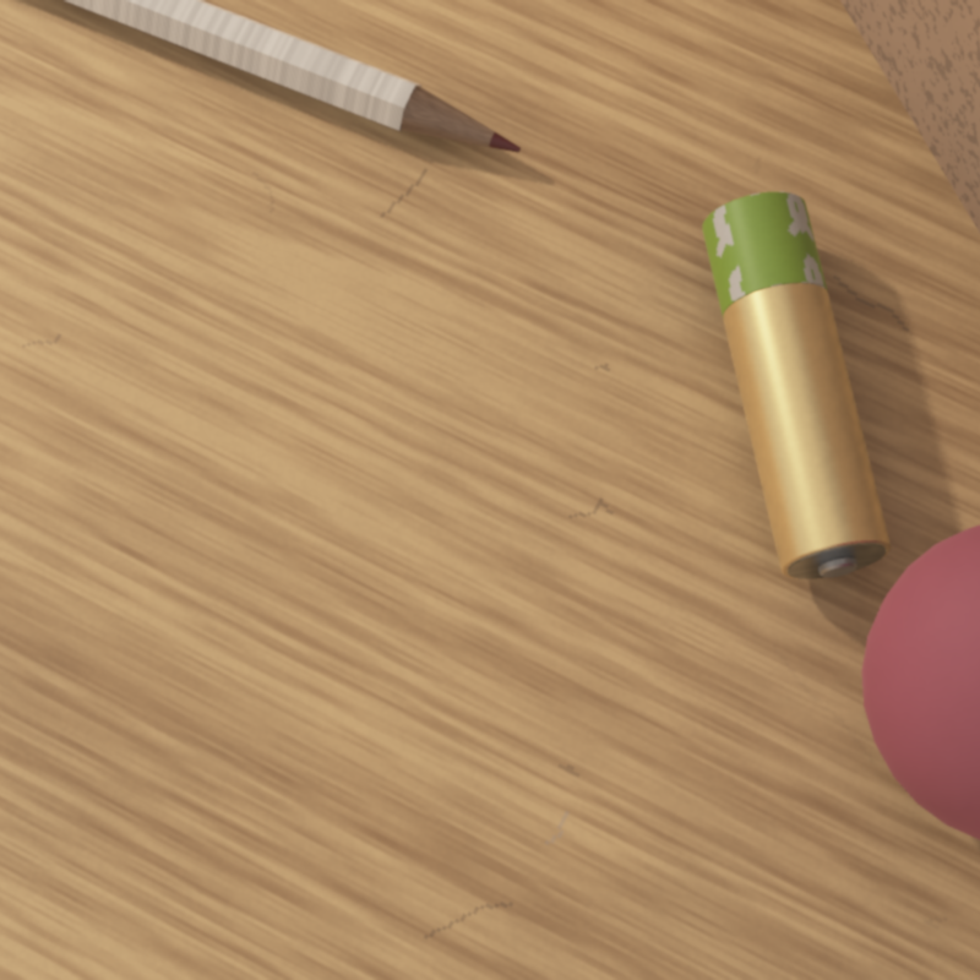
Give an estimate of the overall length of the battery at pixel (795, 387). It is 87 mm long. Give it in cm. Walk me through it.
Real span ≈ 8.7 cm, as given
Answer: 8.7 cm
